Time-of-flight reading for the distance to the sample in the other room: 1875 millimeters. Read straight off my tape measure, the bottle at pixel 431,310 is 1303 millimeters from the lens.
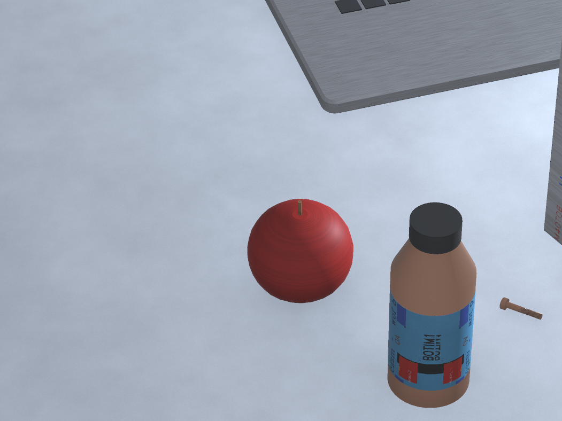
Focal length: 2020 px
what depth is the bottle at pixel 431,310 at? 1303 millimeters
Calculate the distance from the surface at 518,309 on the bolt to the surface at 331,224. around 147 millimeters
